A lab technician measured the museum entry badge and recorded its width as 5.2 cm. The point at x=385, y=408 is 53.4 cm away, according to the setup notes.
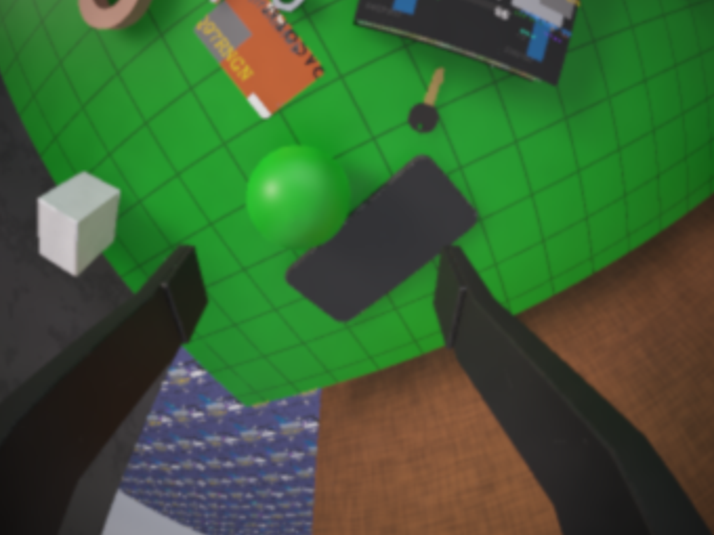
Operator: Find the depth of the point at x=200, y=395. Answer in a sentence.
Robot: The camera is 174 cm from the point at x=200, y=395.
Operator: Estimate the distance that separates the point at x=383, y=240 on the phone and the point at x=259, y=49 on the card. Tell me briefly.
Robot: Straight line: 16.5 cm.
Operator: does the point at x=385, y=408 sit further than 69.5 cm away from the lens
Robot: No
